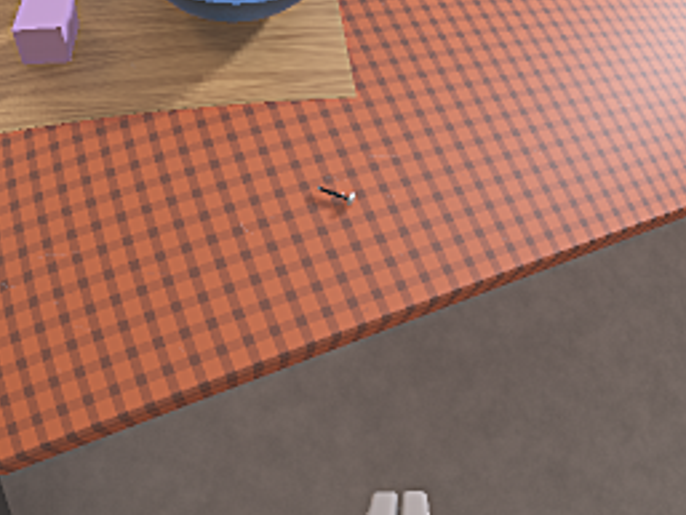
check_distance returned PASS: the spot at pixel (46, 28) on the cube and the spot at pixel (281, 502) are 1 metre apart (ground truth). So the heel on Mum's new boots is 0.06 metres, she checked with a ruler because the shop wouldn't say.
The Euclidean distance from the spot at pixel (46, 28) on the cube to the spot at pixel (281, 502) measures 1 metre.
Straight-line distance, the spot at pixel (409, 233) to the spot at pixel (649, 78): 0.284 metres.
